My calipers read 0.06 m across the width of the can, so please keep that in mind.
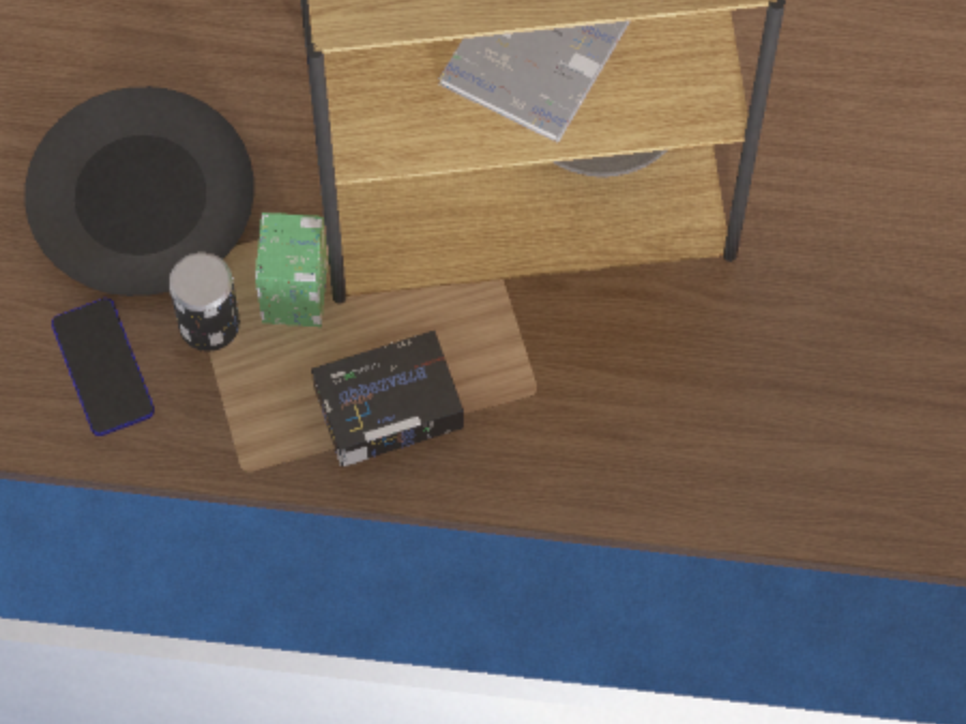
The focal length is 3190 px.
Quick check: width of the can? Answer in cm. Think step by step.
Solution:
True span = 6.0 cm (your figure)
There's nothing to calculate: the width is 6.0 cm.
